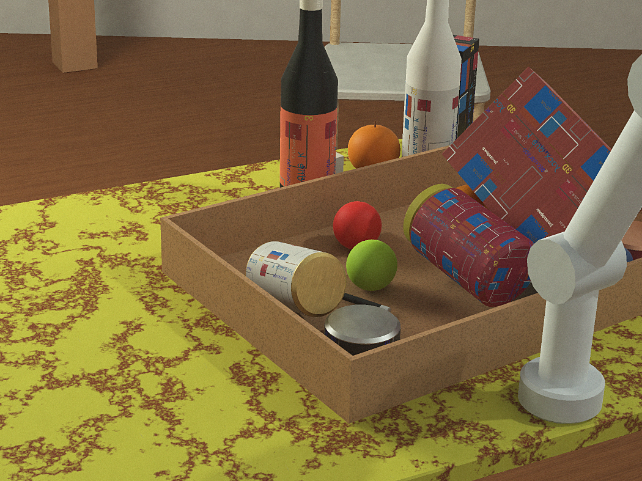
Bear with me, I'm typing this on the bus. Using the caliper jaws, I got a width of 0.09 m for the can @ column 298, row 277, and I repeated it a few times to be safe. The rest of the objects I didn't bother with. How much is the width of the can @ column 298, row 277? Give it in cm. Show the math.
Actual size ≈ 9.0 cm (your figure)
So the width is 9.0 cm.
